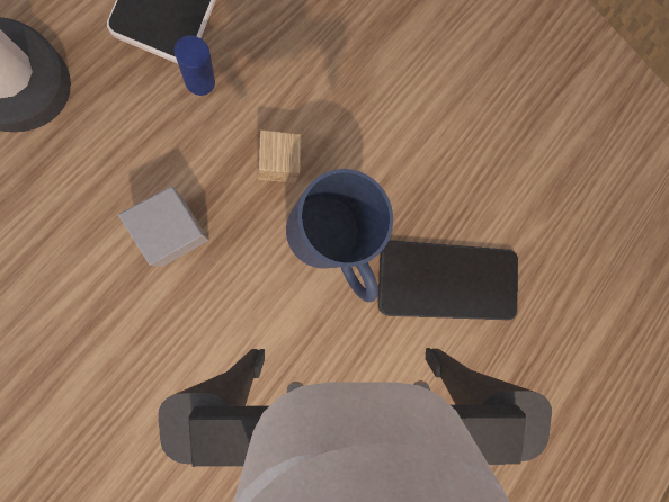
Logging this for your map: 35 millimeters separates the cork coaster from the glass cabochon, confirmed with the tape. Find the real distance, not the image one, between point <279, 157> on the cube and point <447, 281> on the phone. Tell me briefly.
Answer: Just about 210 millimeters.
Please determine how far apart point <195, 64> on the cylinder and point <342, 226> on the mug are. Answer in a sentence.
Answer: My estimate is 190 millimeters.
